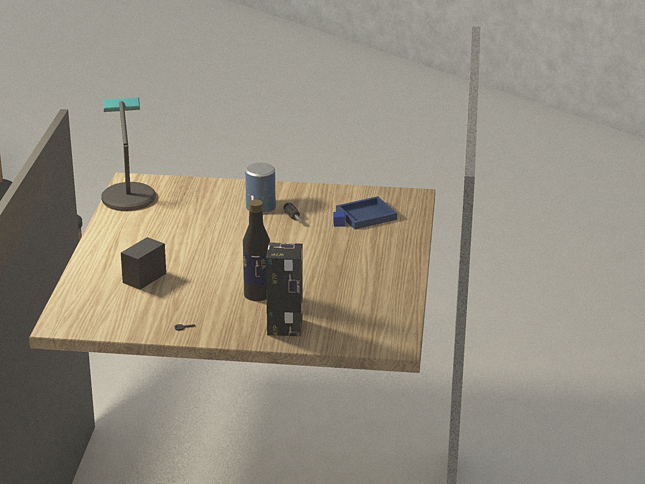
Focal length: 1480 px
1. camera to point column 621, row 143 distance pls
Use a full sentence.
The camera is separated from point column 621, row 143 by 19.7 feet.
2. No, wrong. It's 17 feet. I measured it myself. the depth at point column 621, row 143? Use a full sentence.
In camera coordinates, point column 621, row 143 has a depth of 17 feet.
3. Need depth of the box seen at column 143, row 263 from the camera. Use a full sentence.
The distance between the lens and the box seen at column 143, row 263 is 9.4 feet.
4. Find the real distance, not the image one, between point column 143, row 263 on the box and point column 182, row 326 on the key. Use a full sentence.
Measured point to point, point column 143, row 263 on the box and point column 182, row 326 on the key are 0.6 feet apart.
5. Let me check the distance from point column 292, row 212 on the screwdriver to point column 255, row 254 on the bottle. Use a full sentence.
As the crow flies, point column 292, row 212 on the screwdriver to point column 255, row 254 on the bottle is 1.1 feet.
